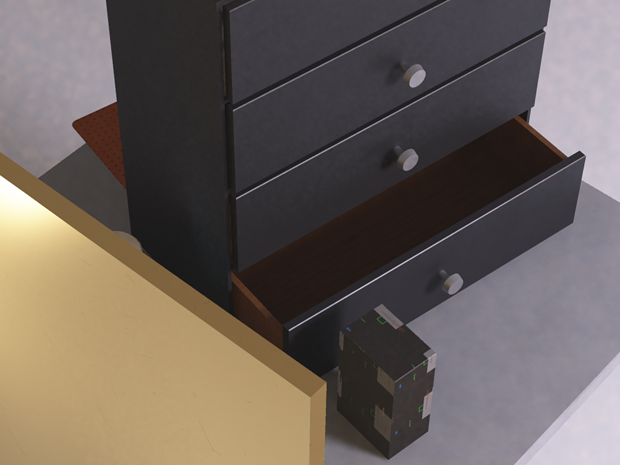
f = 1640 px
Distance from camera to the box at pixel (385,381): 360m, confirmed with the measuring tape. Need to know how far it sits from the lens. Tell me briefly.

That 360m doesn't fit this picture. I'd estimate 1.83m.

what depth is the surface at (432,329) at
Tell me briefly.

Estimated at 2.06m.

